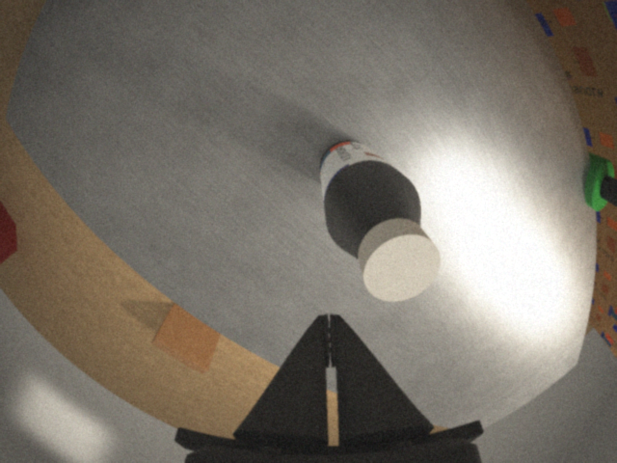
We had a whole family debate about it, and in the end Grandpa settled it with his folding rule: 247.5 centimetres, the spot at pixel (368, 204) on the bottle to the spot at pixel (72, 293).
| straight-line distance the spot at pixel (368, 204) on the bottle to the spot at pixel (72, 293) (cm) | 247.5 |
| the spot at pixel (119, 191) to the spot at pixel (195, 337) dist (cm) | 132.9 |
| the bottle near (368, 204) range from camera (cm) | 10.4 |
